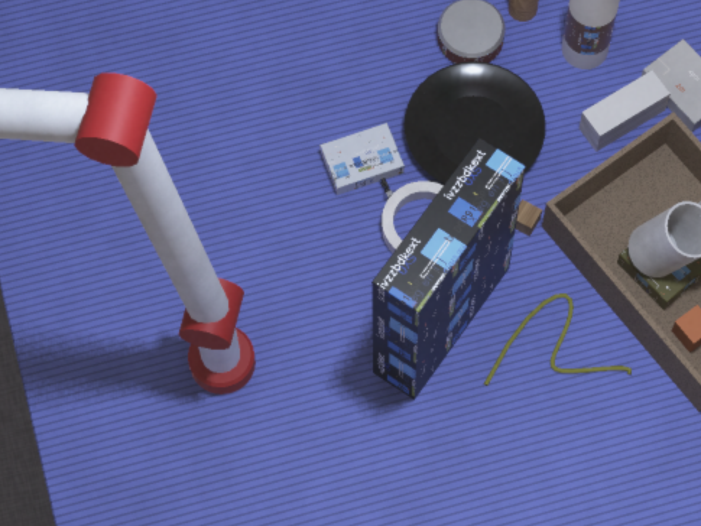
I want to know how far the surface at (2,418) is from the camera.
~10.7 feet

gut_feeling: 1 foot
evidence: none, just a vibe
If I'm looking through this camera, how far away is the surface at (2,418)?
~10.7 feet

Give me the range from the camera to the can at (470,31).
~8.6 feet

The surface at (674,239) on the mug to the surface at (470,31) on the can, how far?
~1.2 feet

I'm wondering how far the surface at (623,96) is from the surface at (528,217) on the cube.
~0.6 feet

